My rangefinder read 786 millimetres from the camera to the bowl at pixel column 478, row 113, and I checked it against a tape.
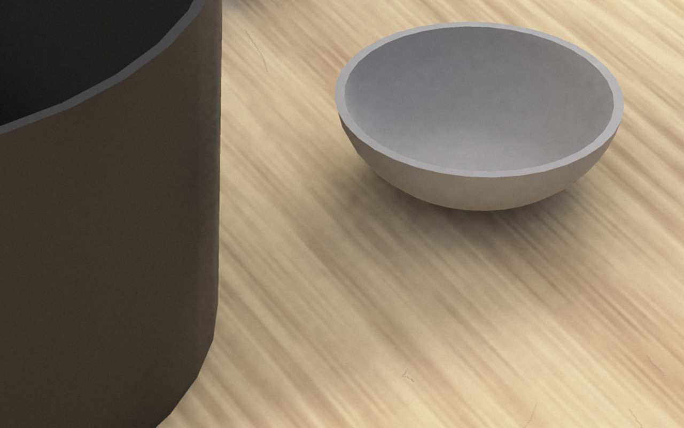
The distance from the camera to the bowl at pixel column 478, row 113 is 786 millimetres.
